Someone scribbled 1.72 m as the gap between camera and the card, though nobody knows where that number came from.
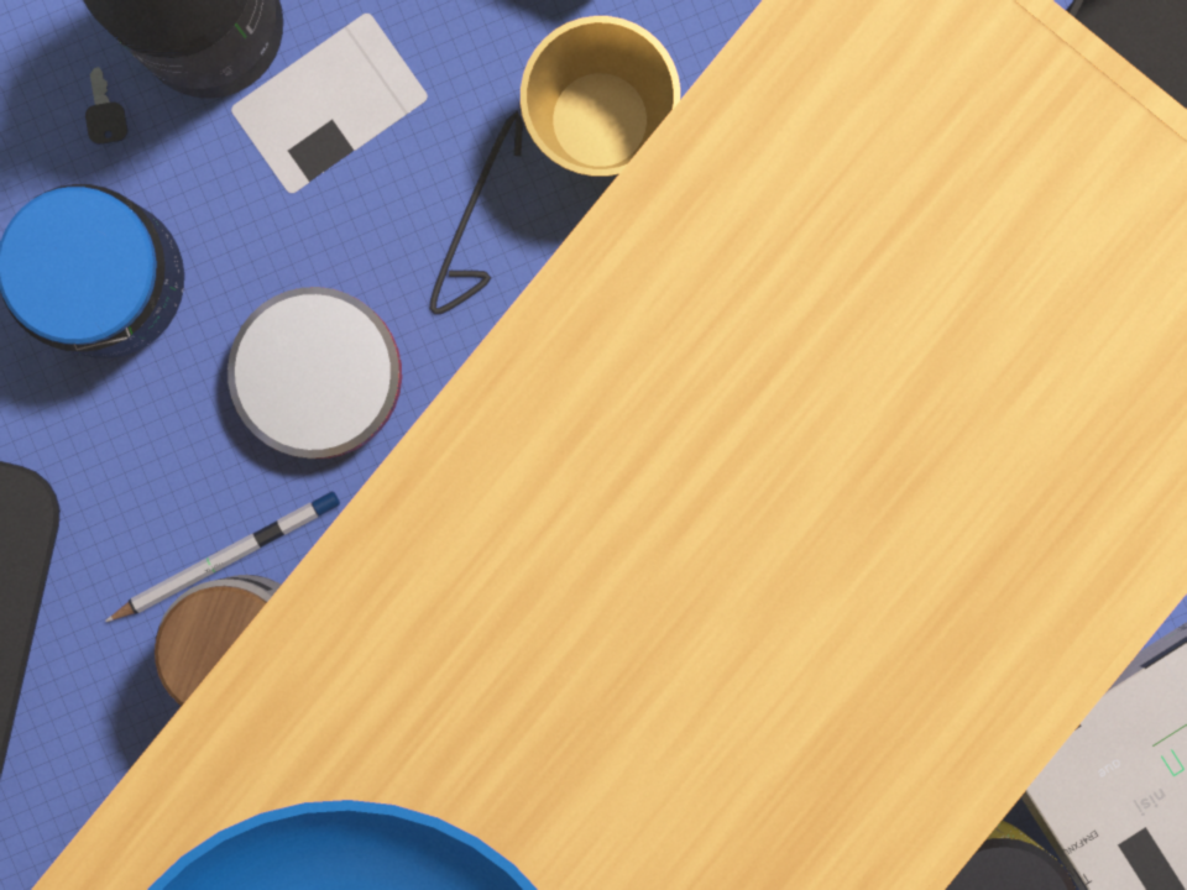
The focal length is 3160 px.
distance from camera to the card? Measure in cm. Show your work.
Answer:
Physical size ≈ 5.4 cm
Opposite edges: (298, 59), (359, 146)
Size in pixels = sqrt((359 - 298)^2 + (146 - 59)^2) = 106 px
Distance = focal length * physical size / size in pixels = 3160 * 5.4 / 106 = 161.0 cm
